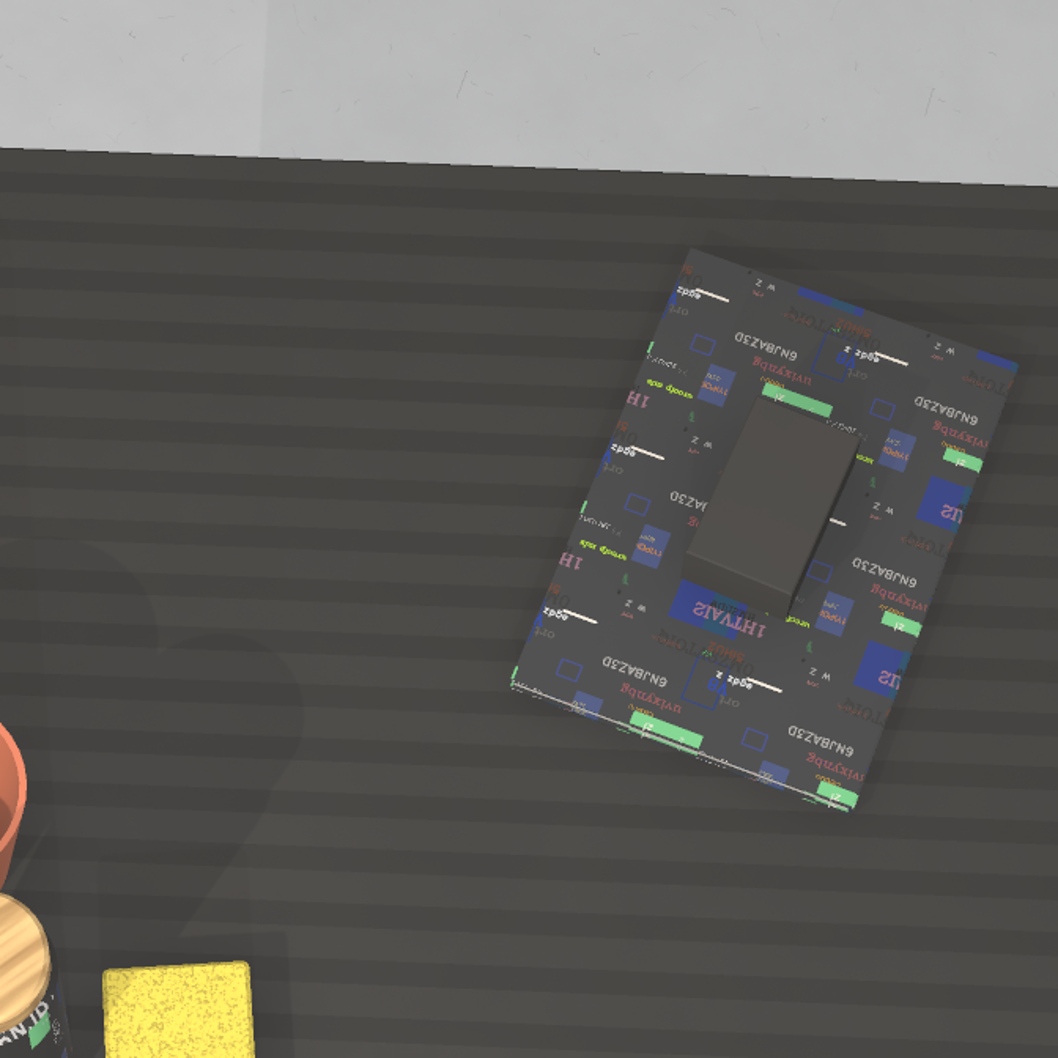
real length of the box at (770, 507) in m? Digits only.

0.09

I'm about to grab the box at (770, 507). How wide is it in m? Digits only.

0.05

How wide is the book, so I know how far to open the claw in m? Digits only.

0.16

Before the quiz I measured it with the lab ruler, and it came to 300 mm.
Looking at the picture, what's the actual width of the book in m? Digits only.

0.3

